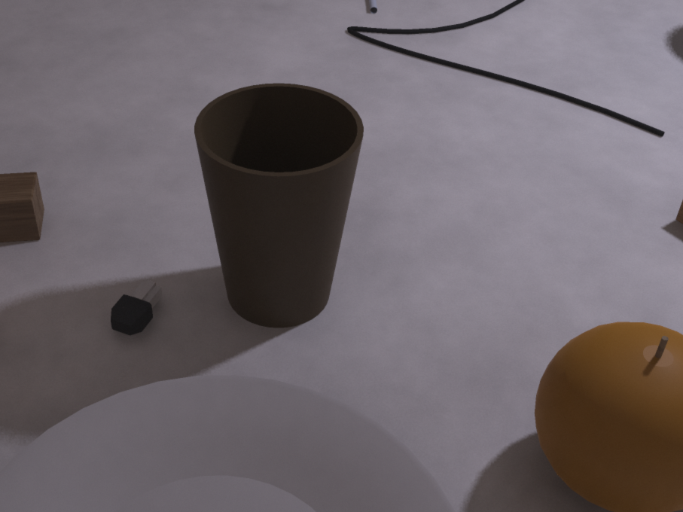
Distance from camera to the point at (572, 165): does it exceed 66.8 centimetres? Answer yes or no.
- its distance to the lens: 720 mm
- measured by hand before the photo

Yes.

